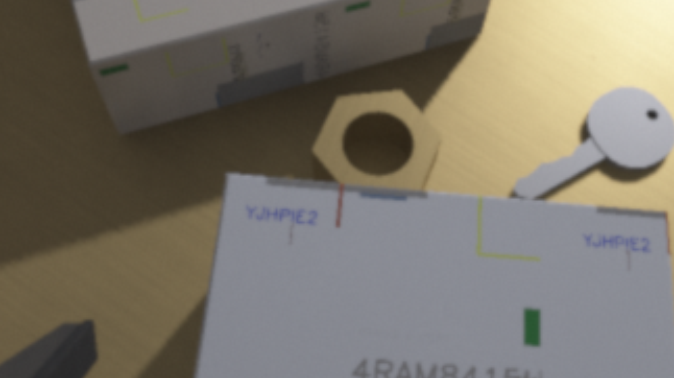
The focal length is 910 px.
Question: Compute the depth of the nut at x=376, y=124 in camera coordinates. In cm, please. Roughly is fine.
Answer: The camera is 27 cm from the nut at x=376, y=124.

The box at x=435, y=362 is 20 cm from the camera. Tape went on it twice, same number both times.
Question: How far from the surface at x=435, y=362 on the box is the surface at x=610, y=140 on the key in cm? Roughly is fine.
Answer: It comes to 11 cm.

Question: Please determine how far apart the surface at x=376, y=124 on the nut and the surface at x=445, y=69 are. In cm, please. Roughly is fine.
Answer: It comes to 3 cm.

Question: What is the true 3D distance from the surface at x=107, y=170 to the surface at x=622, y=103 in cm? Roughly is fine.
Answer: 16 cm

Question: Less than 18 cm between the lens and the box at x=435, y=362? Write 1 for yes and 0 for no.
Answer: 0

